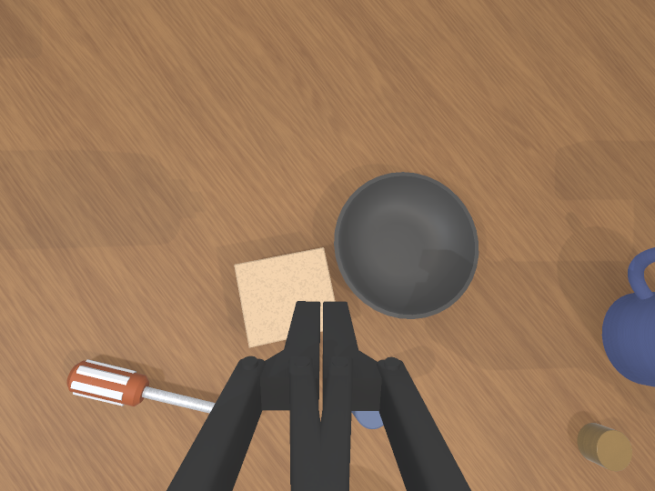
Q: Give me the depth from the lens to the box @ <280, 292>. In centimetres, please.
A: roughly 27.2 cm
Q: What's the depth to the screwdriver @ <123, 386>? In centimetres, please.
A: roughly 26.1 cm
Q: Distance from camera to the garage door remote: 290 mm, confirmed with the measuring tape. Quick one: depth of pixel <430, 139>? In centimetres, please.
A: roughly 33.7 cm
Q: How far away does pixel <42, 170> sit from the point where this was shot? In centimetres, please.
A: roughly 29.7 cm
